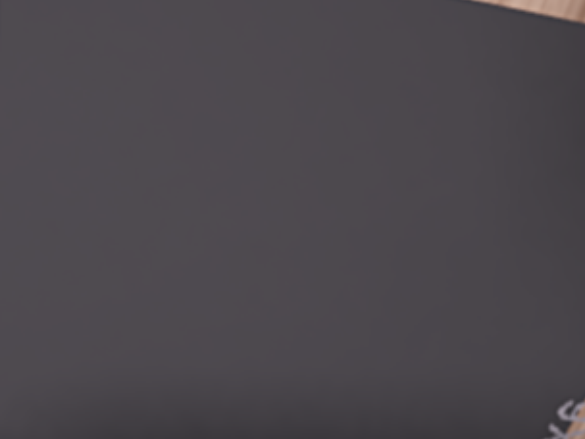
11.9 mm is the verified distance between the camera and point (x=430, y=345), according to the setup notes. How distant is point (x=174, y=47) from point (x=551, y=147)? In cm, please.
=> 5.7 cm.
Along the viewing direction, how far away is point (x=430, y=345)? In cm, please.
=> It looks closer to 11.9 cm, so I'd double-check that 11.9 mm.
